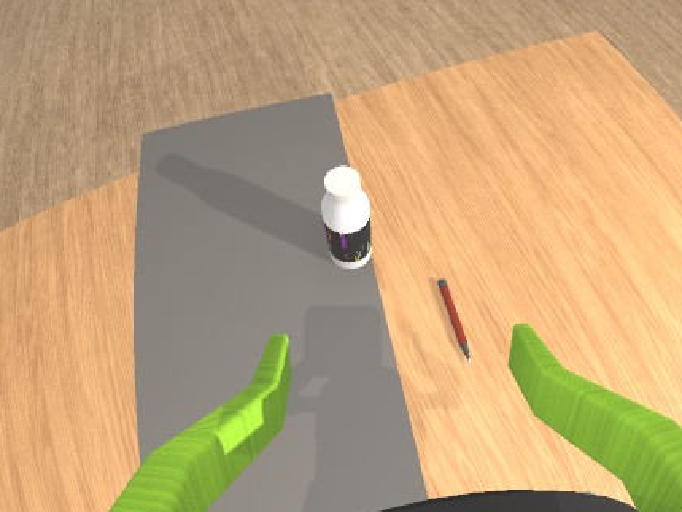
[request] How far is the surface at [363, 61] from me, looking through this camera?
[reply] The distance from the camera to the surface at [363, 61] is 1928 millimeters.
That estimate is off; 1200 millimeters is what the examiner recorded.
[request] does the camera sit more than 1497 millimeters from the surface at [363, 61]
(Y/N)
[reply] N.
